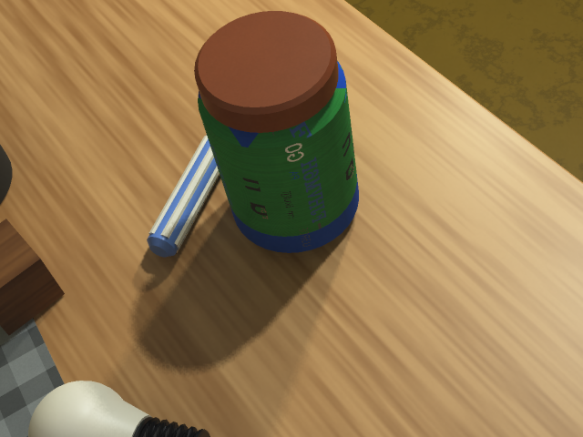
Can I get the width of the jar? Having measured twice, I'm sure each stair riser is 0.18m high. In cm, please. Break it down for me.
Depth ≈ 37.5 cm
Edges: (213, 153), (348, 109)
Size in the image = √((348 - 213)² + (153 - 109)²) = 142 px
Focal length ≈ 870 px
Real size = depth × size in the image / focal length = 37.5 × 142 / 870 = 6.1 cm
